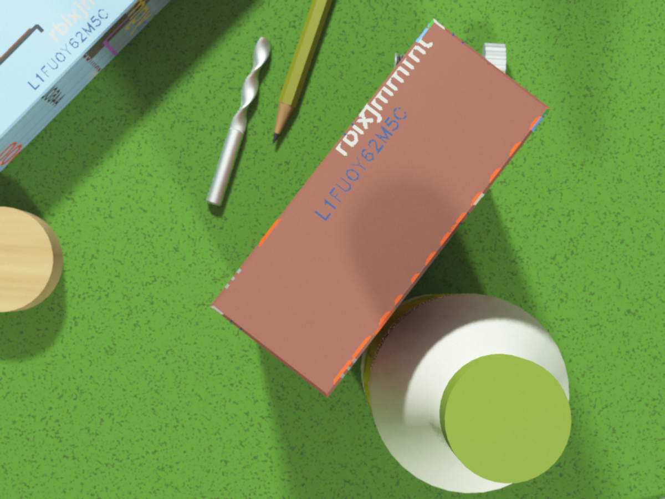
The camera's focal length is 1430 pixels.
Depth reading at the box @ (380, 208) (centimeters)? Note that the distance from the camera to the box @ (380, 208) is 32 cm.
32

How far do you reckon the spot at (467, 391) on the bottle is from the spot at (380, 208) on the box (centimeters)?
5.8

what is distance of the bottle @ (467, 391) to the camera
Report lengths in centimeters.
27.8

